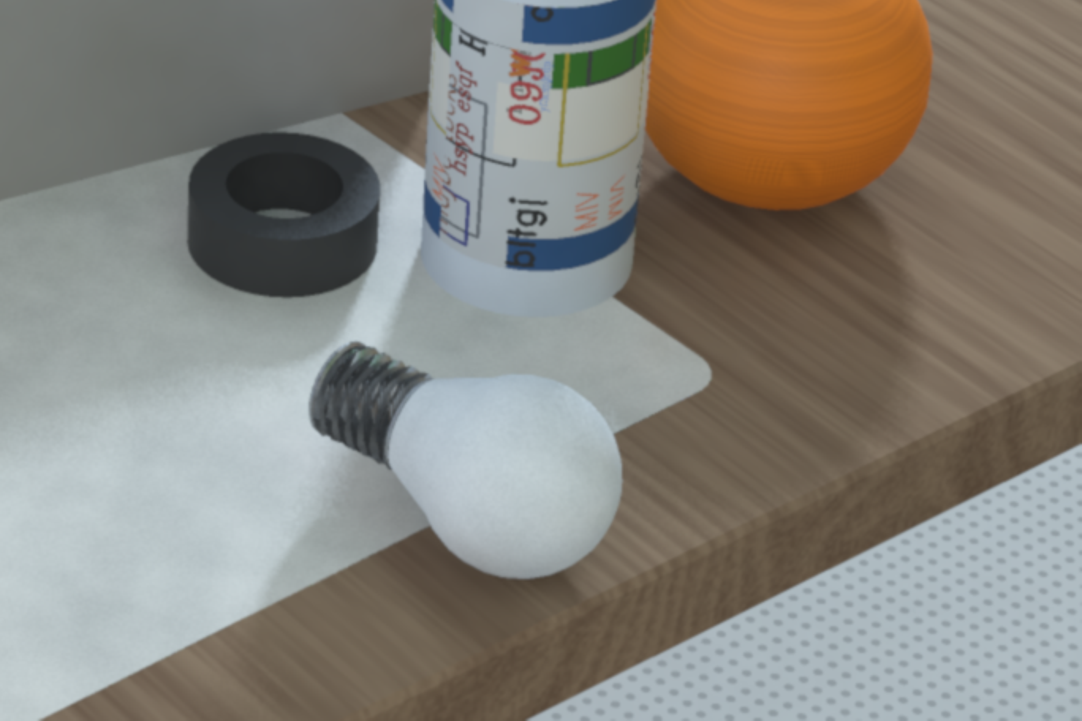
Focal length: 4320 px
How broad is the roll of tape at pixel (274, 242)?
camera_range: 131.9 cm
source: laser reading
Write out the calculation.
Distance ≈ 131.9 cm (your figure)
Opposite edges: (189, 215), (378, 215)
Span in pixels = 378 − 189 = 189 px
True span = distance × span in pixels / focal length = 131.9 × 189 / 4320 = 5.8 cm
